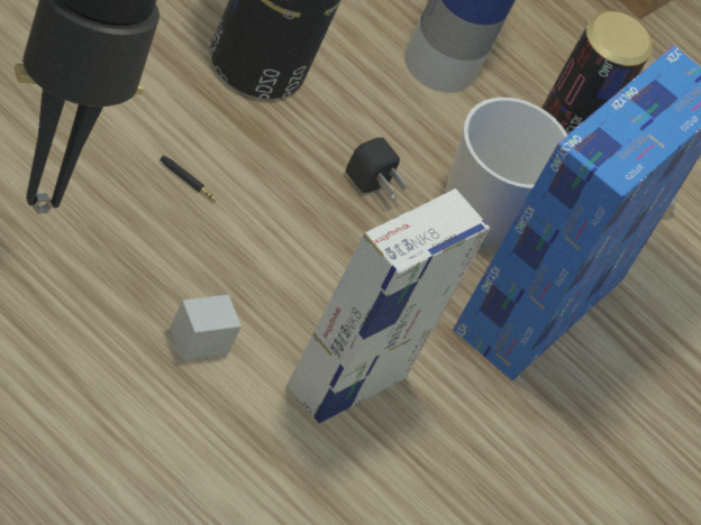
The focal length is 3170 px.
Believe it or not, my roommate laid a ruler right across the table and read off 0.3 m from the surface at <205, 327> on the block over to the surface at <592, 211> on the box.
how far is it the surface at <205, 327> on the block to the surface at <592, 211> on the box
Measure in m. 0.3 m
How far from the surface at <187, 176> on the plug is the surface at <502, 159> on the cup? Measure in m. 0.26 m
